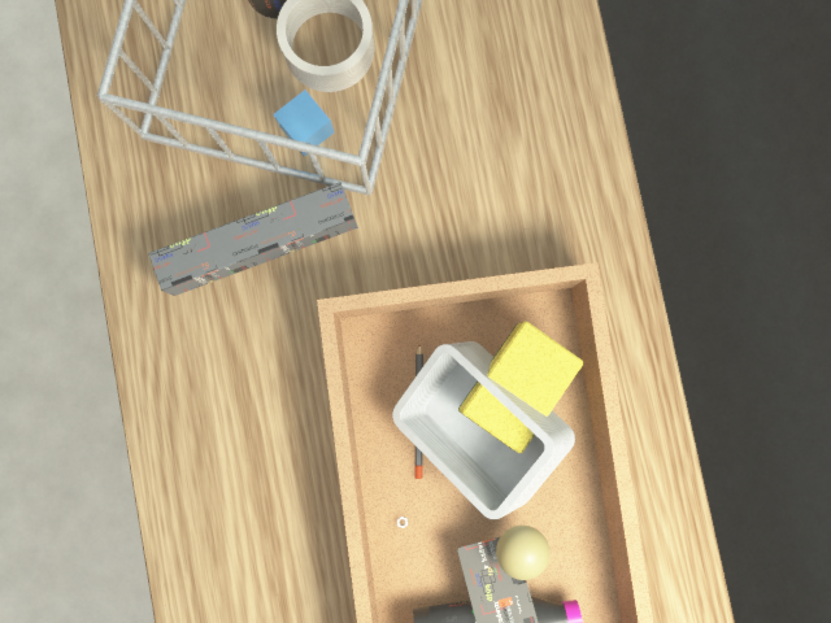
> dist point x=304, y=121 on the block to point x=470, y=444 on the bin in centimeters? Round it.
approximately 35 centimetres
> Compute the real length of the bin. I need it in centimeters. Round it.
approximately 15 centimetres
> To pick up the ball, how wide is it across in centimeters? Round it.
approximately 5 centimetres
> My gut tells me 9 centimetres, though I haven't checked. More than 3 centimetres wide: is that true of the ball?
yes
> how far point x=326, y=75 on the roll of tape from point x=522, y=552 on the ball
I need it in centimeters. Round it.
approximately 48 centimetres
